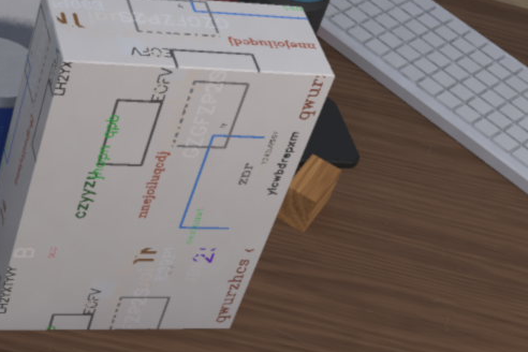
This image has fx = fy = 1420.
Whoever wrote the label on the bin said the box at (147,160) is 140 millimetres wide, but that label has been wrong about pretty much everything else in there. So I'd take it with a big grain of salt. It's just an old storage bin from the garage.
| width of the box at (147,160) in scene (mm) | 166 |
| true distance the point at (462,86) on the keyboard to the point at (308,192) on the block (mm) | 235 |
